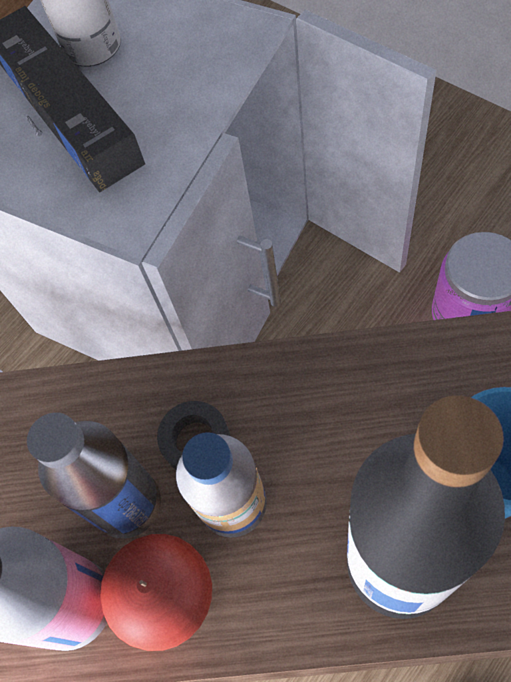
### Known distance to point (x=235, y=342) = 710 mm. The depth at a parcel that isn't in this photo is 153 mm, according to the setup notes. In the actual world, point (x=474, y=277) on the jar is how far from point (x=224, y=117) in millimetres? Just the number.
275

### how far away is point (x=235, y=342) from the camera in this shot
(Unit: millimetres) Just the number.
710

